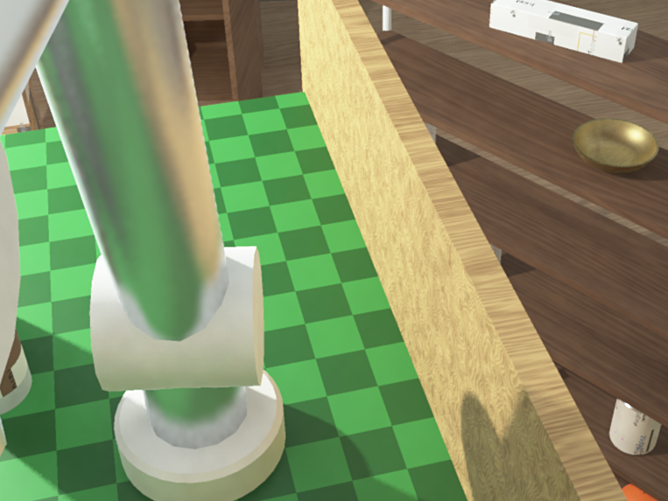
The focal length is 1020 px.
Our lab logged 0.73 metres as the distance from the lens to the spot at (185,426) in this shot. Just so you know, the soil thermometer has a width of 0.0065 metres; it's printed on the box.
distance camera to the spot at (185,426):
0.73 metres
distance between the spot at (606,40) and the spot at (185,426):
1 metre
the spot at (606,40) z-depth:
1.48 metres
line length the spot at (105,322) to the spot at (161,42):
0.24 metres
